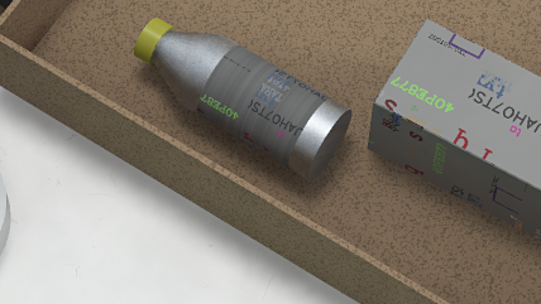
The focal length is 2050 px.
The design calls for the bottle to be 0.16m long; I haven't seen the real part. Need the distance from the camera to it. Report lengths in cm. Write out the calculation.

Real span ≈ 15.0 cm
Opposite edges: (140, 34), (336, 148)
Apparent span = sqrt((336 - 140)^2 + (148 - 34)^2) = 227 px
Depth = focal length * real span / apparent span = 2050 * 15.0 / 227 = 135.5 cm
